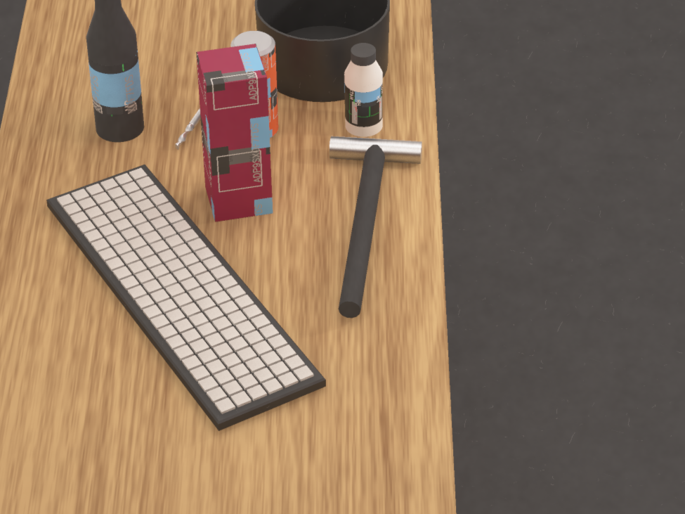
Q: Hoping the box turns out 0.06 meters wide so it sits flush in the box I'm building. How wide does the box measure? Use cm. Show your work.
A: Distance: about 248.9 cm
Opposite edges: (201, 135), (269, 130)
Size in the image = sqrt((269 - 201)^2 + (135 - 130)^2) = 68 px
Focal length: about 2180 px
Real size = distance * size in the image / focal length = 248.9 * 68 / 2180 = 7.8 cm
